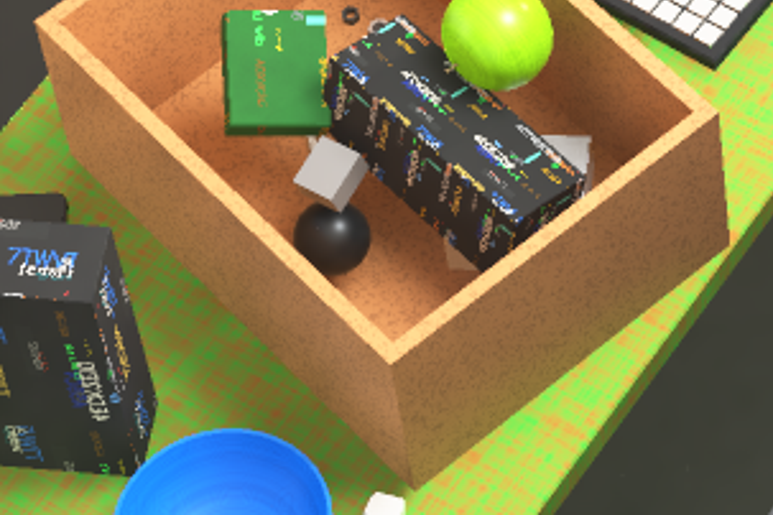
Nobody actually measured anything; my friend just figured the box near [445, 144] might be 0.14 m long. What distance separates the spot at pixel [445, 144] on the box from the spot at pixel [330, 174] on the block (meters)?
About 0.1 m.
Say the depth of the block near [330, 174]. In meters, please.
About 3.49 m.
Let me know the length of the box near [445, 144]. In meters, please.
About 0.2 m.
